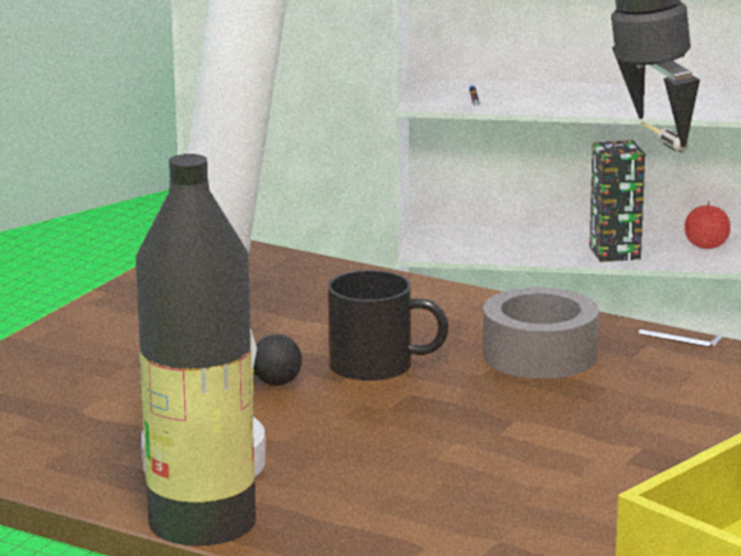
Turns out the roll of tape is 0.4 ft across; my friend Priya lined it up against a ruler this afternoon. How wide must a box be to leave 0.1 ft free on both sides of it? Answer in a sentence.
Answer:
That would be 0.6 ft.
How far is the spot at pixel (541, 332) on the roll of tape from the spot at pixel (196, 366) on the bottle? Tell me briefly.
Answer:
Straight line: 1.7 ft.
